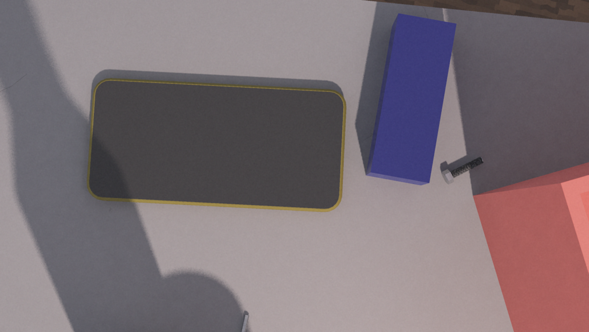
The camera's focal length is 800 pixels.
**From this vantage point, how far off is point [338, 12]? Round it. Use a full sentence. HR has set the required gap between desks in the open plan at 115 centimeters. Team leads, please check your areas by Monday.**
Measured from the camera, point [338, 12] is 52 centimeters away.

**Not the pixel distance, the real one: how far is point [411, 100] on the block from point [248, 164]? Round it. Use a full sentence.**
The 3D distance between point [411, 100] on the block and point [248, 164] comes to 11 centimeters.

